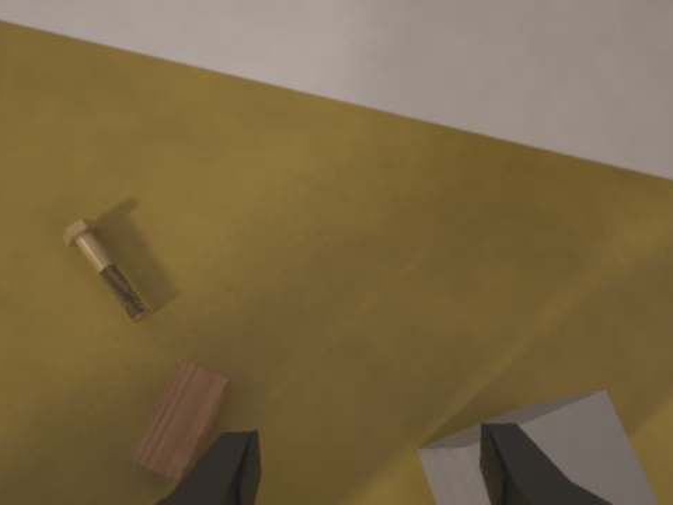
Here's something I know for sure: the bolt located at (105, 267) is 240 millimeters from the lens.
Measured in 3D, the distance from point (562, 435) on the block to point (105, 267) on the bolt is 180 millimeters.
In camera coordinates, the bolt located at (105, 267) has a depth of 240 millimeters.
